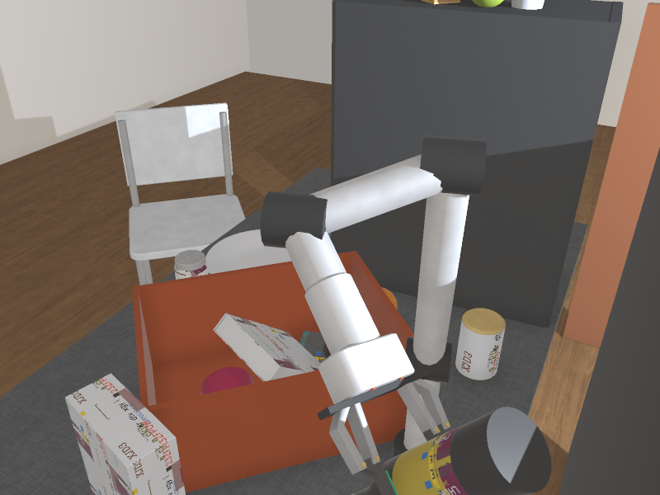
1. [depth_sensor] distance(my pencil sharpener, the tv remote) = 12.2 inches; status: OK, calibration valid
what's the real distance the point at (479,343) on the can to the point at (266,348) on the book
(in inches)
14.7 inches
